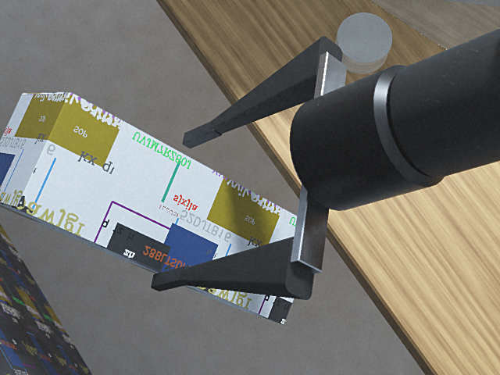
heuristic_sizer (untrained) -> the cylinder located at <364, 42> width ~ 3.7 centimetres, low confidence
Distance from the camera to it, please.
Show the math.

Actual size ≈ 4.2 cm
Edge pixels: (337, 34), (388, 51)
Apparent size = √((388 - 337)² + (51 - 34)²) = 54 px
Focal length ≈ 830 px
Distance = focal length × actual size / apparent size = 830 × 4.2 / 54 = 64.6 cm
